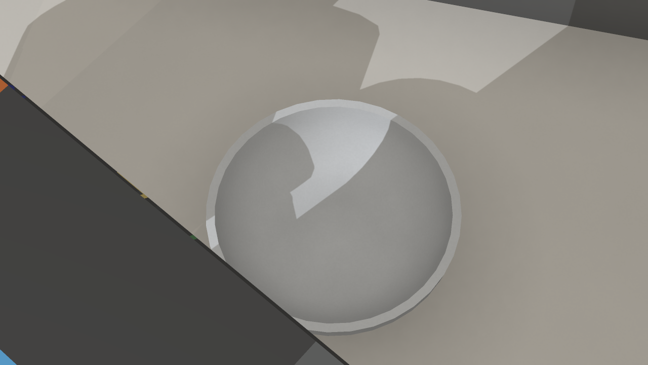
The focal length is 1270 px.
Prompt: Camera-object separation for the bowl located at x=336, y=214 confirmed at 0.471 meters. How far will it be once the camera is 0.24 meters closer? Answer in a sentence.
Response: It works out to 0.231 meters.

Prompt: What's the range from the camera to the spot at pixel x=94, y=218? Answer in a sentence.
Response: The depth at the spot at pixel x=94, y=218 is 0.235 meters.

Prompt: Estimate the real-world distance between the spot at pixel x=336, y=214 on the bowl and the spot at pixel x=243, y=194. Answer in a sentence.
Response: From the spot at pixel x=336, y=214 on the bowl to the spot at pixel x=243, y=194 it is 0.035 meters.

